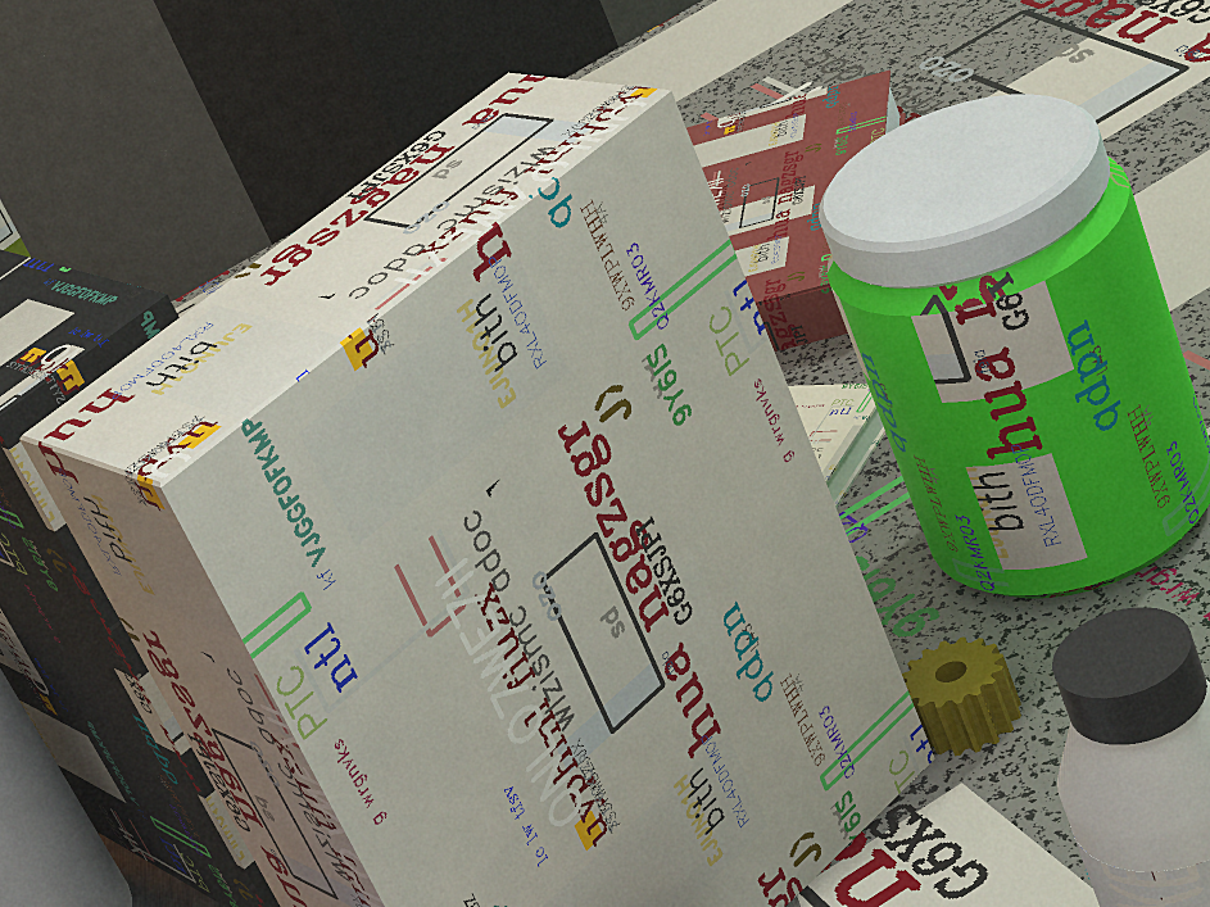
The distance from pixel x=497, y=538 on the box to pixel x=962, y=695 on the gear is 17 centimeters.
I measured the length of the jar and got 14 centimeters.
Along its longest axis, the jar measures 14 centimeters.
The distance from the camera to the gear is 74 centimeters.
